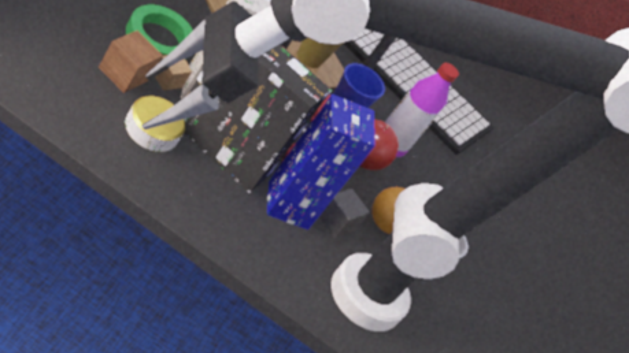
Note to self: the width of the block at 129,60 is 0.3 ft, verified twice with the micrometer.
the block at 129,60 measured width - 0.3 ft.
